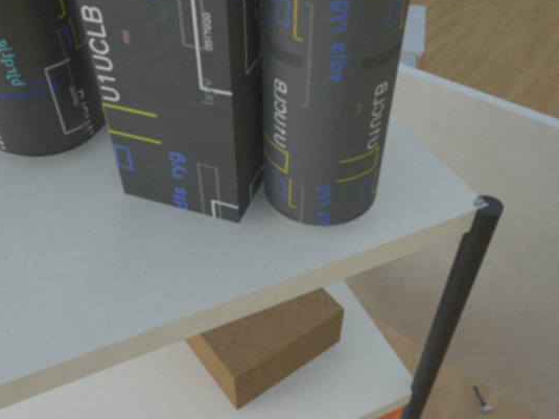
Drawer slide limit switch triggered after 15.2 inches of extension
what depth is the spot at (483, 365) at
45.8 inches
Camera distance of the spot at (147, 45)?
8.3 inches
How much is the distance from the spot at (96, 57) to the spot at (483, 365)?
44 inches
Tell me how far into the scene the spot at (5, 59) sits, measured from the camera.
9.9 inches
